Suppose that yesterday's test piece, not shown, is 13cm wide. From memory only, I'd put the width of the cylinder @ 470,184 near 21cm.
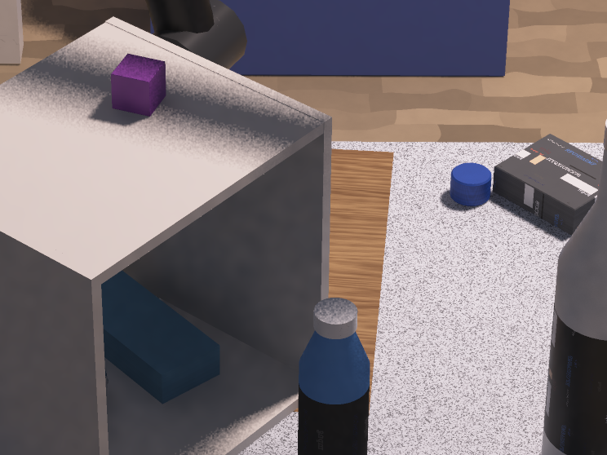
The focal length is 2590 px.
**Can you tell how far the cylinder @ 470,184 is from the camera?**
The depth is 212cm.

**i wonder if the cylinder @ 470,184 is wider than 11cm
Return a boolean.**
false

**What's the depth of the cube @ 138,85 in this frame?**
Its depth is about 180cm.

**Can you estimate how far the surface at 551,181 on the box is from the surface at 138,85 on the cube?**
Roughly 46cm in a straight line.

